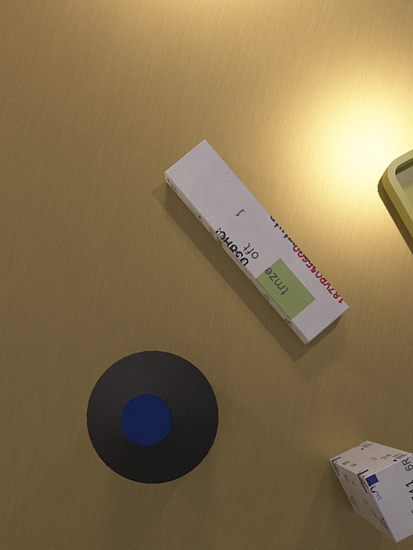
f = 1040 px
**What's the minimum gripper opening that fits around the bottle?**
3.4 in

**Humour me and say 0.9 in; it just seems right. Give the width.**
3.4 in

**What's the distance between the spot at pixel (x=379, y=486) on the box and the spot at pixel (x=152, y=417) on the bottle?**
7.7 in

